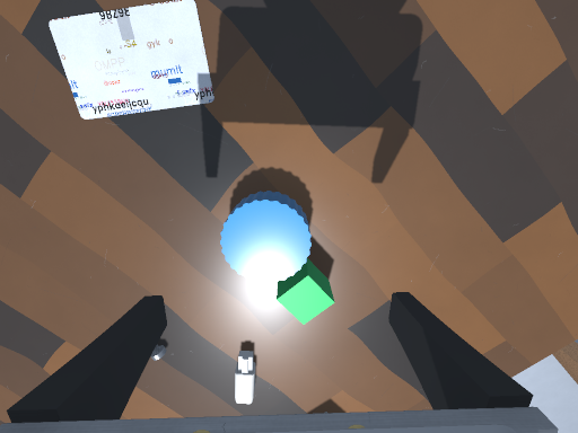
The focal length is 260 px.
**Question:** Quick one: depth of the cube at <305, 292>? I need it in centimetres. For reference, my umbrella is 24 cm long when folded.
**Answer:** roughly 17.4 cm

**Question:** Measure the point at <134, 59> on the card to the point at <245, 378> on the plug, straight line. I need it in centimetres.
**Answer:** roughly 24.2 cm

